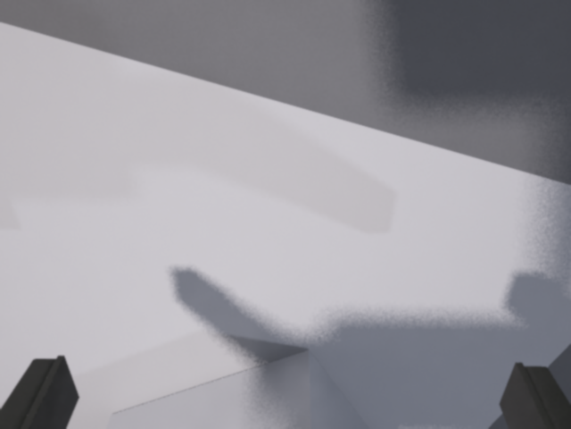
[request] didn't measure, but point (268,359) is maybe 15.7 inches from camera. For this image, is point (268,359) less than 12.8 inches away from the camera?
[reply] Yes
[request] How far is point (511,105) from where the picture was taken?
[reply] About 5.5 inches
